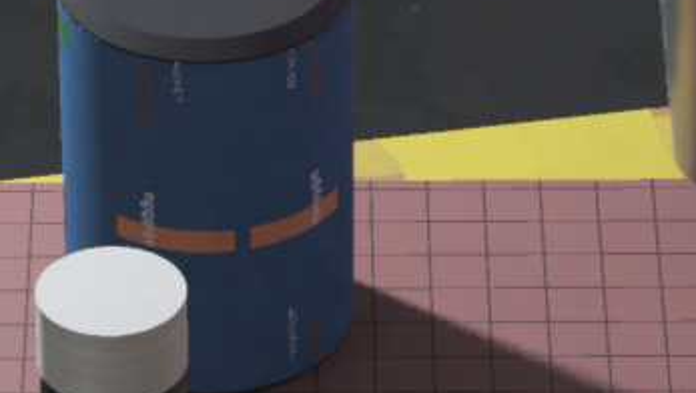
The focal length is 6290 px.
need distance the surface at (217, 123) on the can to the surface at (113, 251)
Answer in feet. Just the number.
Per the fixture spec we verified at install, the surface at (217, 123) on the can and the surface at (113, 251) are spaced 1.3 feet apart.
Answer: 1.3
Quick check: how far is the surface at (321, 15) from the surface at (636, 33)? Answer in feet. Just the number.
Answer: 6.7
